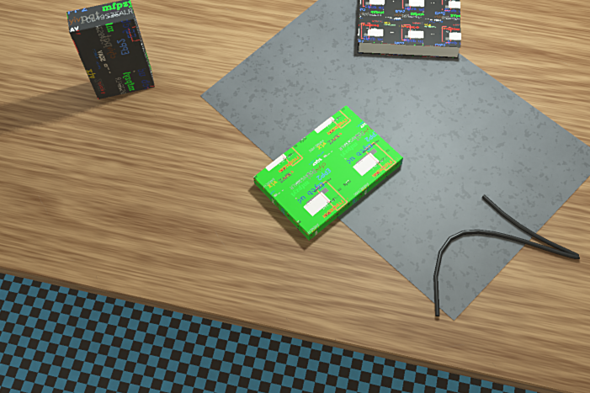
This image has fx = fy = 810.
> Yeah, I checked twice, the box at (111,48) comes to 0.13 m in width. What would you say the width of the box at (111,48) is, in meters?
0.13
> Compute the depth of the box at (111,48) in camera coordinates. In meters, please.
1.64
